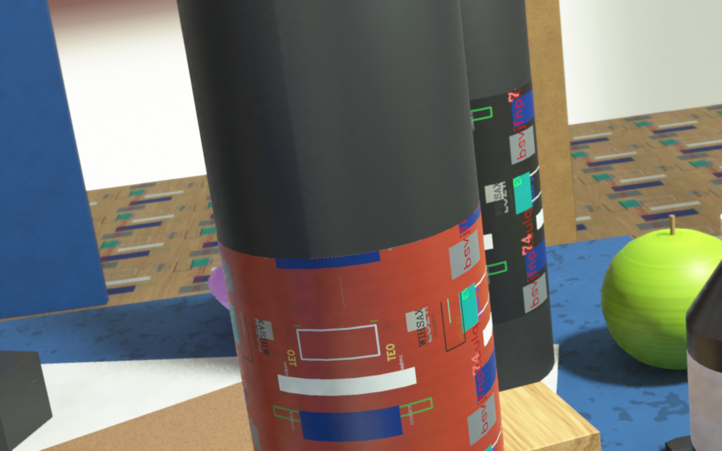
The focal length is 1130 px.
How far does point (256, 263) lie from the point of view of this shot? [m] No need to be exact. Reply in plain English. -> Approximately 0.35 metres.
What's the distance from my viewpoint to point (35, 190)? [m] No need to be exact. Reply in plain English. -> The depth is 3.42 metres.
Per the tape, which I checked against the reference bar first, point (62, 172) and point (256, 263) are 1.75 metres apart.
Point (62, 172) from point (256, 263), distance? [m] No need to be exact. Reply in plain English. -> No need to estimate: it's 1.75 metres.
